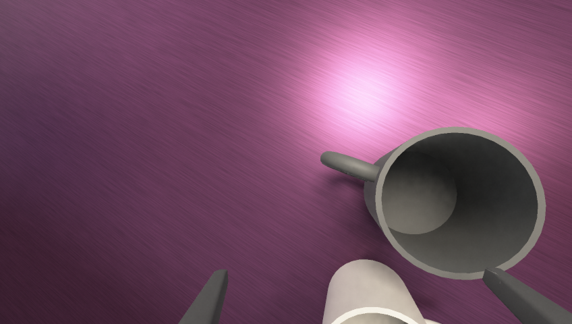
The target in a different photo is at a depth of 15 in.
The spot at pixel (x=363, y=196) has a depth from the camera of 9 in.
